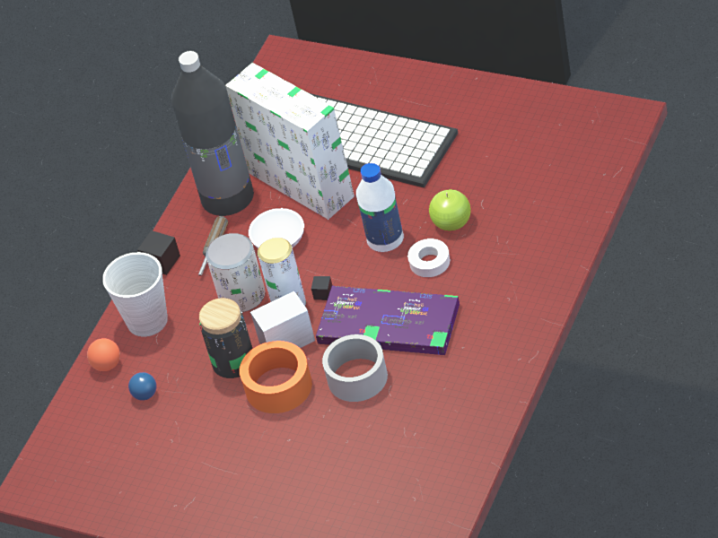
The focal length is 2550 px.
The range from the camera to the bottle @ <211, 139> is 4 m.
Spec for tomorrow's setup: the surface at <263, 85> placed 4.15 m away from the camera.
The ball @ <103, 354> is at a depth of 3.9 m.
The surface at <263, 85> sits 4.02 m from the camera.
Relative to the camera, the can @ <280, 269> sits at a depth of 3.87 m.
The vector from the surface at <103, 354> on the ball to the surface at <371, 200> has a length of 0.47 m.
